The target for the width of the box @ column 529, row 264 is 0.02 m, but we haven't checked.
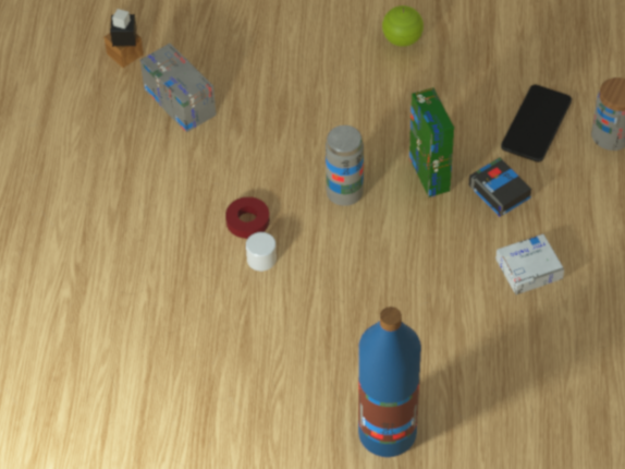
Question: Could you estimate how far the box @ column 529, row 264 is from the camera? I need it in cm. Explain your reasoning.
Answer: Real size ≈ 9.0 cm
Edges: (504, 273), (555, 255)
Size in pixels = √((555 - 504)² + (273 - 255)²) = 54 px
Focal length ≈ 1740 px
Depth = focal length × real size / size in pixels = 1740 × 9.0 / 54 = 290.0 cm
